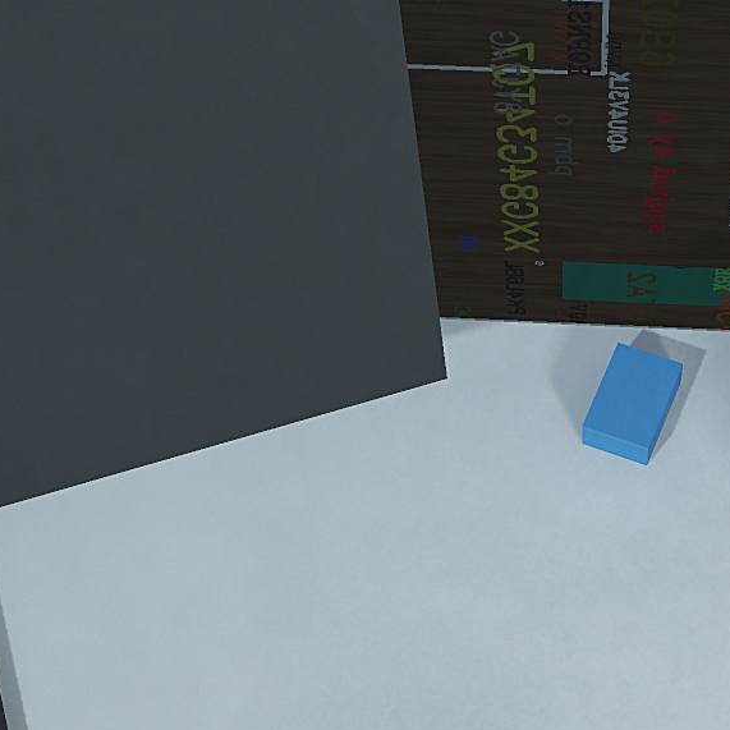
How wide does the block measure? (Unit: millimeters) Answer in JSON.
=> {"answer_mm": 26}
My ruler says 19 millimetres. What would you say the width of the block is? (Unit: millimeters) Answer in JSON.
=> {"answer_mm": 19}
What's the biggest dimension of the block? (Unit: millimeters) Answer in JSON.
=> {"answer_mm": 29}
